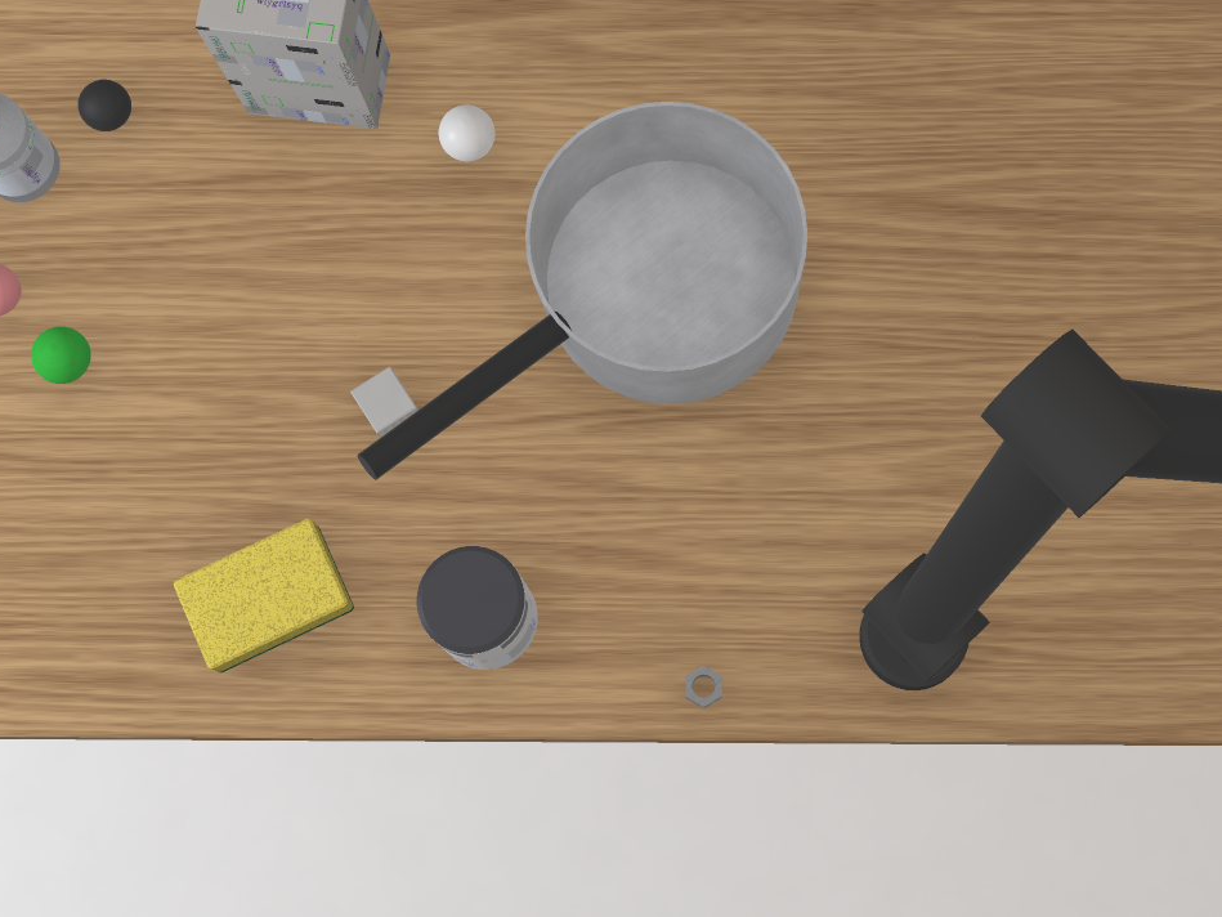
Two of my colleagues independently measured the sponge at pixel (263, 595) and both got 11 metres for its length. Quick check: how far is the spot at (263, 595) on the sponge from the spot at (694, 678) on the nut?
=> 0.32 metres
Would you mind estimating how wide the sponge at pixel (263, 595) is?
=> 0.07 metres
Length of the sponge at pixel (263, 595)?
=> I think there's been a mix-up: it looks like 0.11 metres, not 11 metres.
